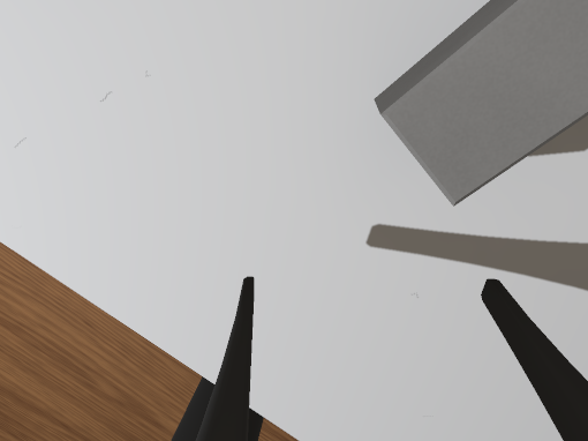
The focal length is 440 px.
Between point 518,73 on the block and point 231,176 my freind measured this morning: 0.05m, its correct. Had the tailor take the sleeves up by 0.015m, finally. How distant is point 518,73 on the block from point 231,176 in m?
0.05m.
